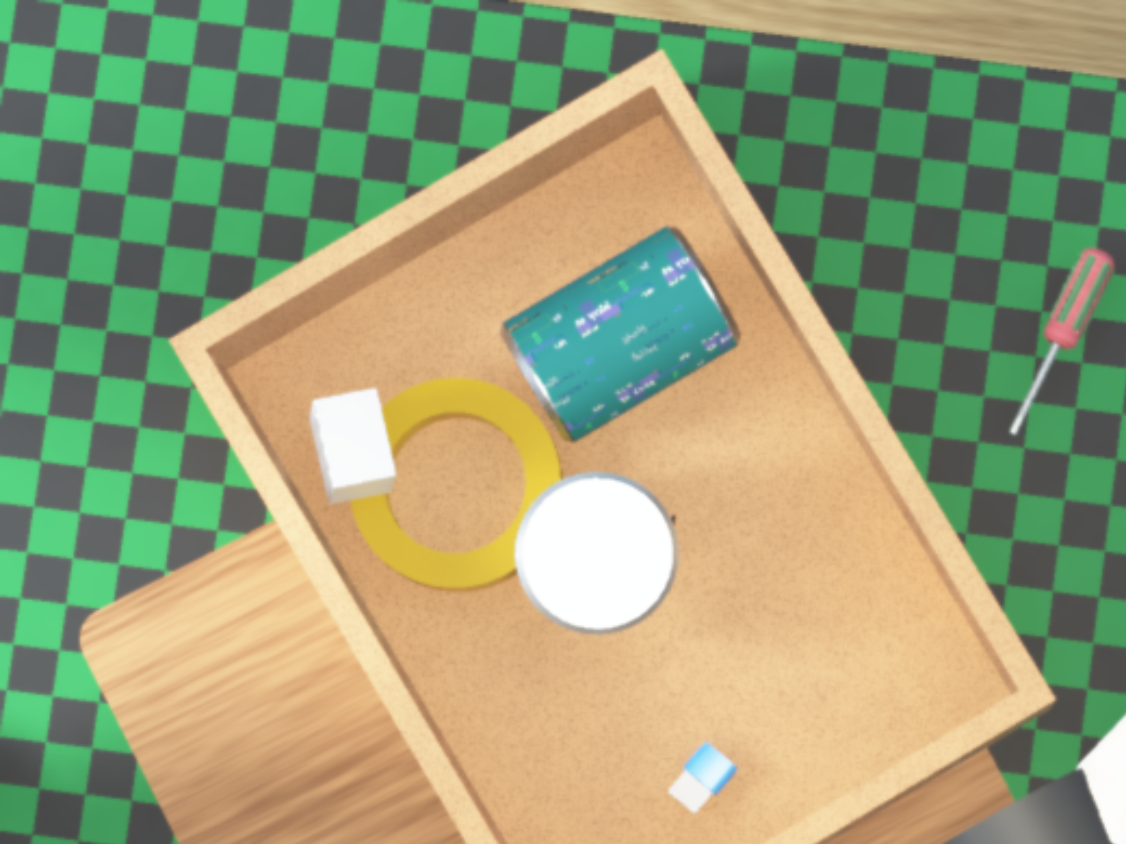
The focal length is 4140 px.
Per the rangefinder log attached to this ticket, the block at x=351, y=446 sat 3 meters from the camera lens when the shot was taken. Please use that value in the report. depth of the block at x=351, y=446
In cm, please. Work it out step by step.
Distance from the camera ≈ 300.0 cm, as given
No estimate is needed, so the answer is 300.0 cm.
